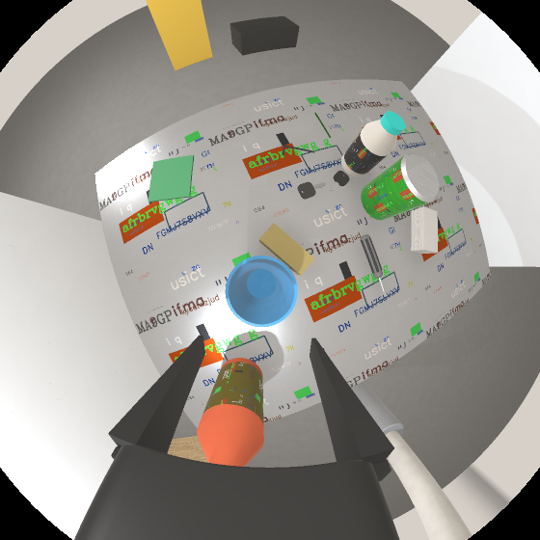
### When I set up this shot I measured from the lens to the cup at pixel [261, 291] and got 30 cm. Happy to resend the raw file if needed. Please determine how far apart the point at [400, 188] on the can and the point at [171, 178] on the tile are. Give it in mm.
334 millimetres.

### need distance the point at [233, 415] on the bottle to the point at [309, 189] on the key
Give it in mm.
312 millimetres.

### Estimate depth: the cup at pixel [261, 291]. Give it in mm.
300 millimetres.

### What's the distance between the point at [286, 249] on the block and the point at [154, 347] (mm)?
270 millimetres.

